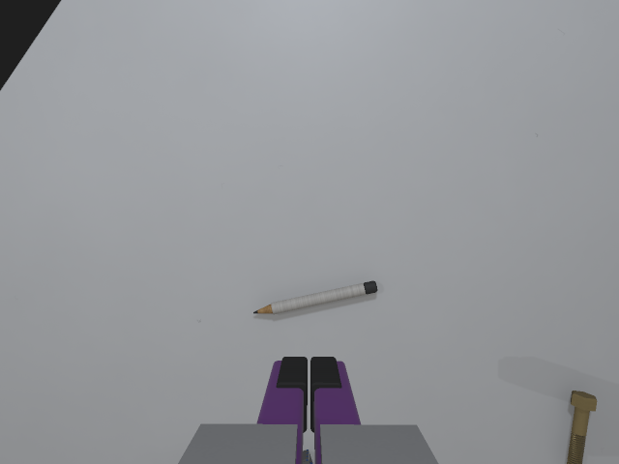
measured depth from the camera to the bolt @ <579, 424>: 313 mm
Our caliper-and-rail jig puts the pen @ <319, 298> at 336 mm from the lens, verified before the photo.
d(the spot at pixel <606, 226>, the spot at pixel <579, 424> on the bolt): 163 mm
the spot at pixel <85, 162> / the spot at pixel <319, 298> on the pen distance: 221 mm
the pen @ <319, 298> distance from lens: 336 mm
